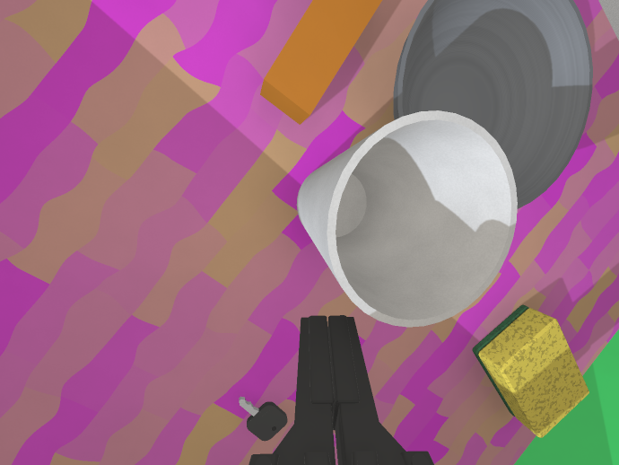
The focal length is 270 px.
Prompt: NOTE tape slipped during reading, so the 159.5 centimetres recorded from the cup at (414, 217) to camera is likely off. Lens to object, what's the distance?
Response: 15.7 centimetres

